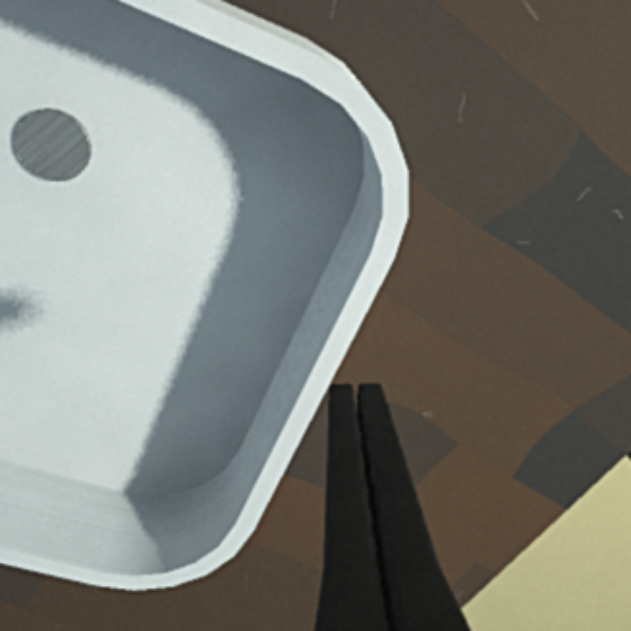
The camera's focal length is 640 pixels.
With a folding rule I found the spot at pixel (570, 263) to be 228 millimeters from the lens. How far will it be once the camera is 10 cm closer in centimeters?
12.8 cm
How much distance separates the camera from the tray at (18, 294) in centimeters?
21.6 cm
